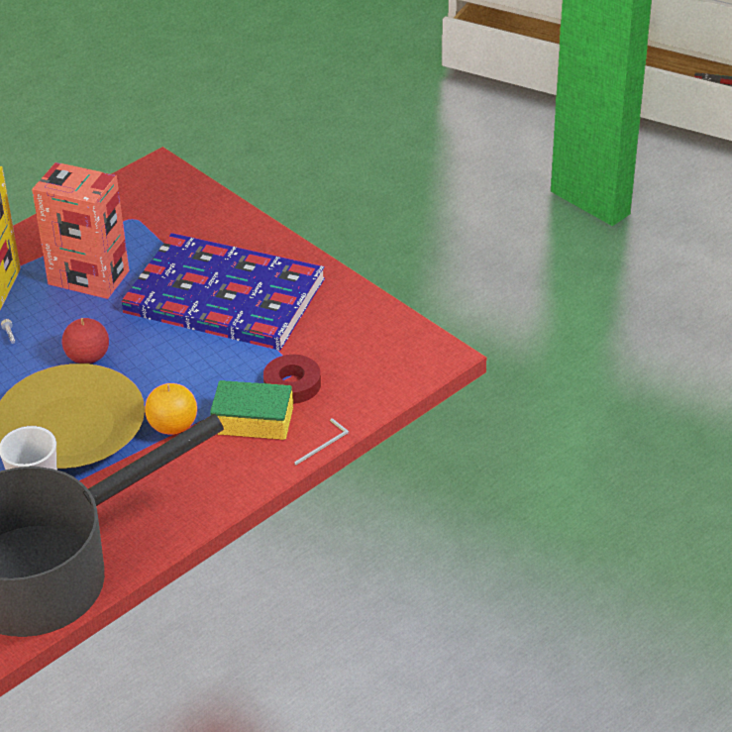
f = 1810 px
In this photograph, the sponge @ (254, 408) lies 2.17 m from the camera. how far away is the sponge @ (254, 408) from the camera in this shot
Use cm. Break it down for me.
Depth = 217.0 cm (as stated)
There's nothing to calculate: the depth is 217.0 cm.
